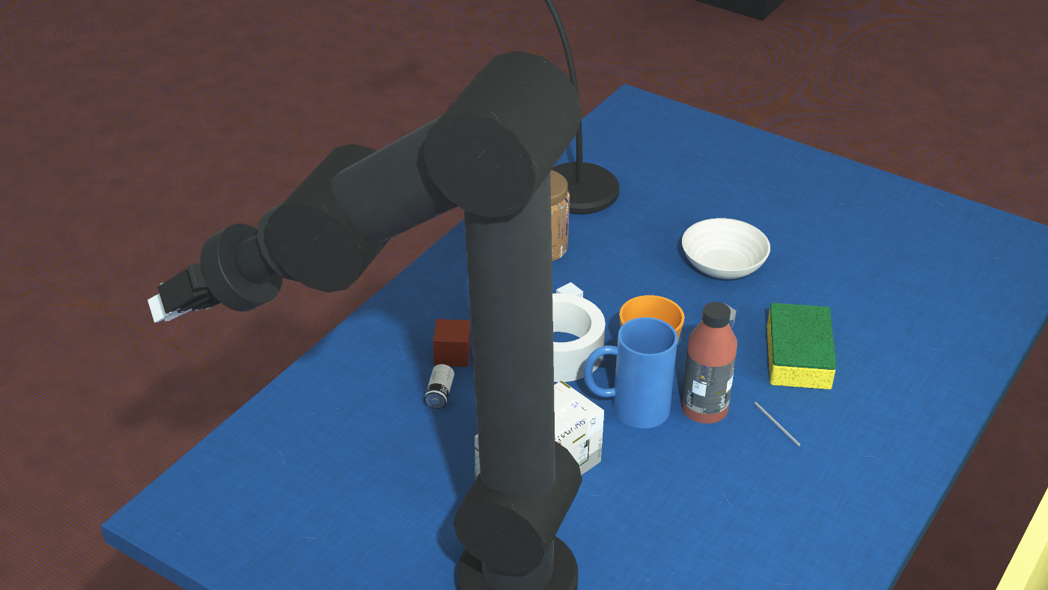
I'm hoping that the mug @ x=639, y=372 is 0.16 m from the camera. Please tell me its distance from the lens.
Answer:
1.6 m
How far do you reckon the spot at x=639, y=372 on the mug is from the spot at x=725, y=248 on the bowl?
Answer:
0.37 m
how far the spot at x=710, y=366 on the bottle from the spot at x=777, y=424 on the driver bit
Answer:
0.12 m
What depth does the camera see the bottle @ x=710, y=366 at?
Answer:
1.6 m
